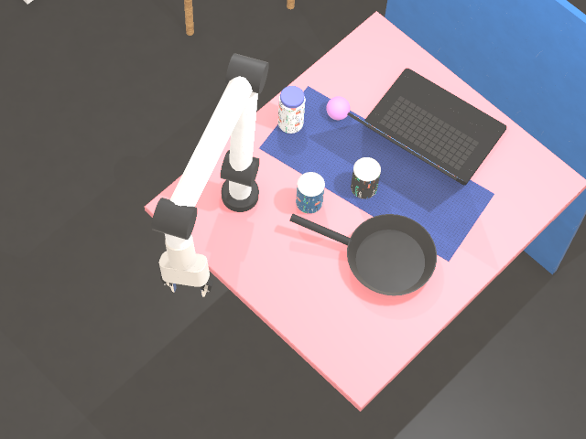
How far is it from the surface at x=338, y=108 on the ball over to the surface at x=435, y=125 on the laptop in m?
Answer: 0.28 m
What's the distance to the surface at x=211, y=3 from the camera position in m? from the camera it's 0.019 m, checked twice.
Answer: Roughly 4.71 m. The 0.019 m figure must have the wrong number or unit.
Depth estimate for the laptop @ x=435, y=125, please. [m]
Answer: 3.66 m
